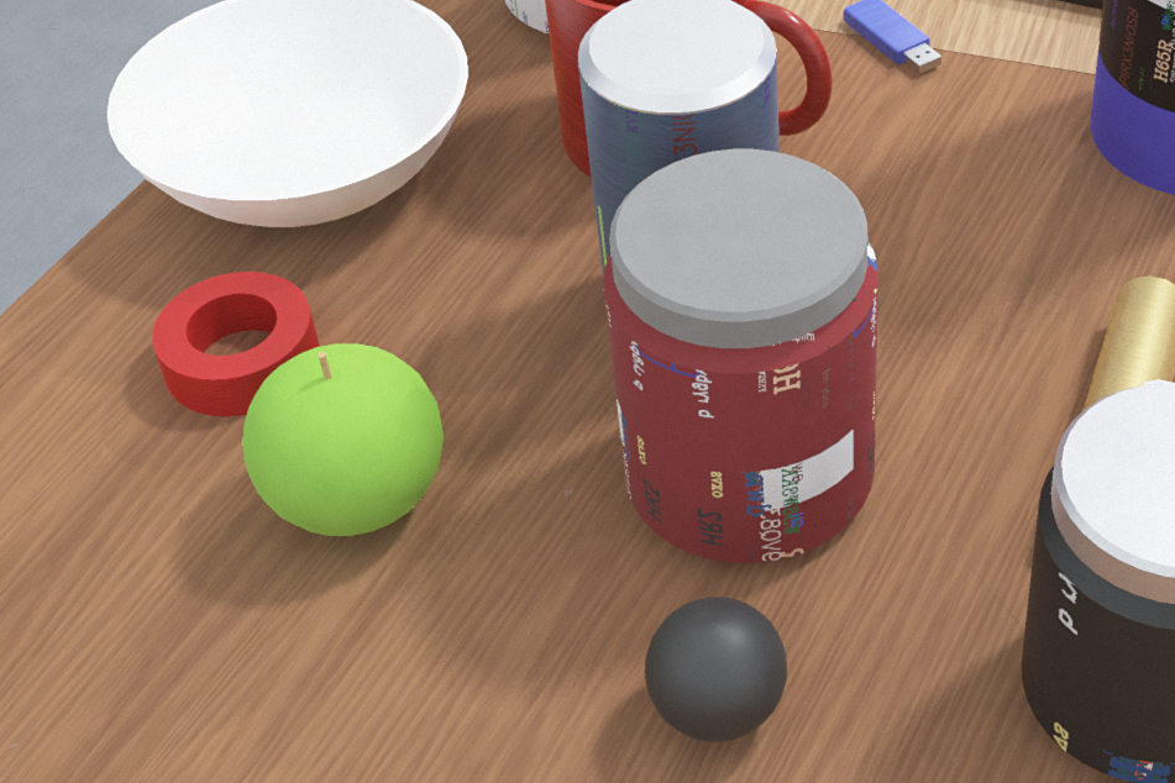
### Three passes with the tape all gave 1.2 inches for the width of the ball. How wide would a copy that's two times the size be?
2.4 inches

